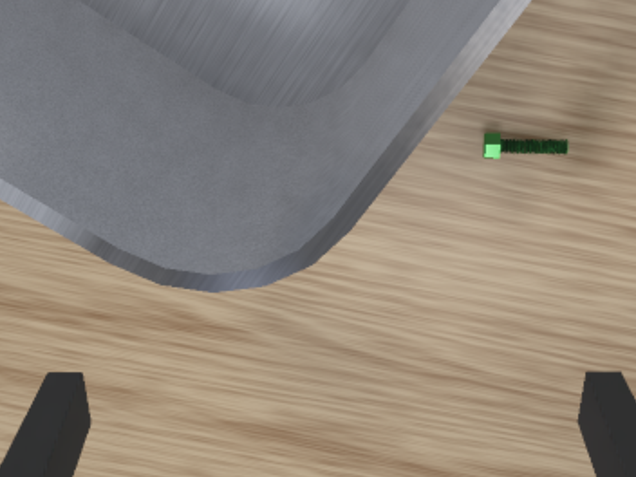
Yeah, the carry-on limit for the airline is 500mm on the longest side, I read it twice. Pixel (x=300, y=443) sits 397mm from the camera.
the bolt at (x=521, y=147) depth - 313mm.
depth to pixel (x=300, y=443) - 397mm.
